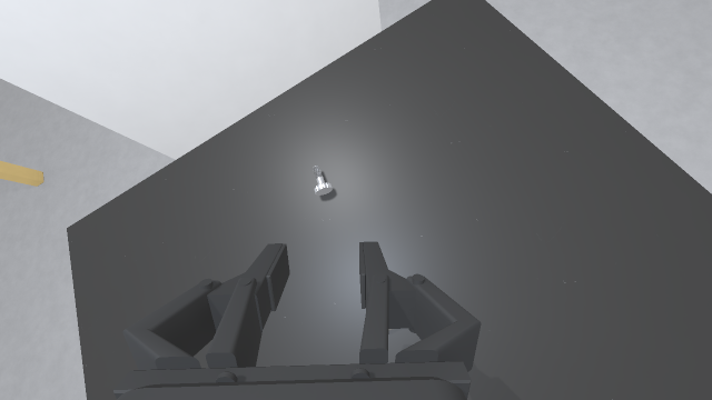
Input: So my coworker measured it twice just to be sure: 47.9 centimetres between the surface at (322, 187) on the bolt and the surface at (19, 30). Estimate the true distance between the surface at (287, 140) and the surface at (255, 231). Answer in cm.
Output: 11.2 centimetres
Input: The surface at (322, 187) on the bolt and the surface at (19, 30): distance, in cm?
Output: 47.9 centimetres
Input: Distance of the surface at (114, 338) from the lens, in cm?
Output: 26.7 centimetres
